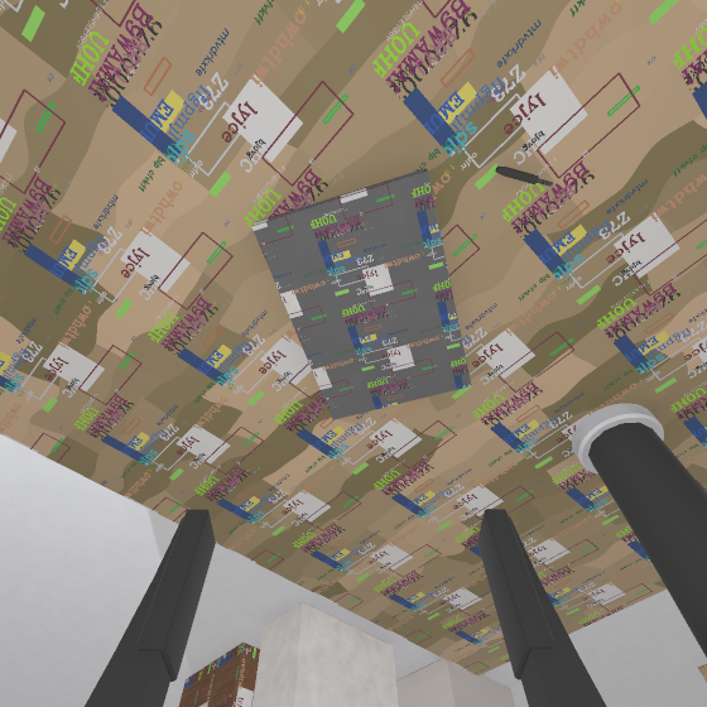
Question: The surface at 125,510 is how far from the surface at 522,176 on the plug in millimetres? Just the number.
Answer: 1712

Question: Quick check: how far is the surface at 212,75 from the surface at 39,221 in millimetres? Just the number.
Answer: 188

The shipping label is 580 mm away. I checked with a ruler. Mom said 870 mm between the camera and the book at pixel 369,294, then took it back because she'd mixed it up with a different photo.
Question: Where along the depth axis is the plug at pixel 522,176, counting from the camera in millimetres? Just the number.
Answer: 362

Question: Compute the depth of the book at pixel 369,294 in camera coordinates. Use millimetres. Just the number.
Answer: 409

